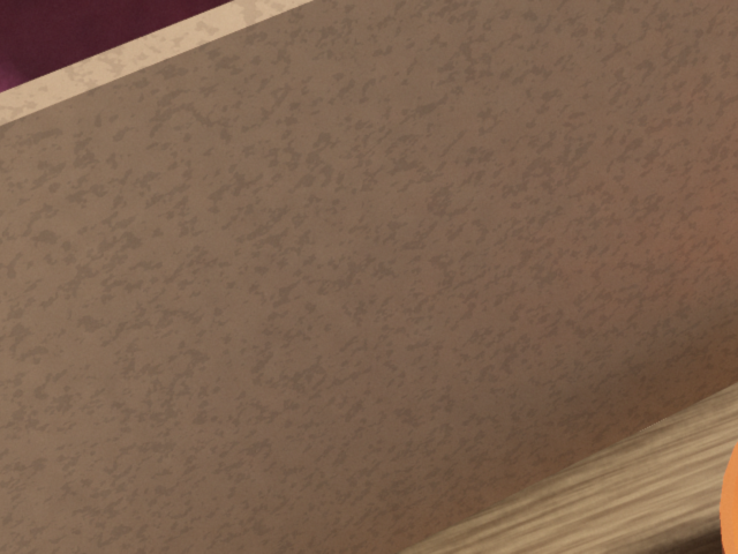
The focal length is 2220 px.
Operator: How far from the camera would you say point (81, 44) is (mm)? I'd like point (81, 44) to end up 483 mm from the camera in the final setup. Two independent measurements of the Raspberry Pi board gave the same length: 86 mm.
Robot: roughly 602 mm
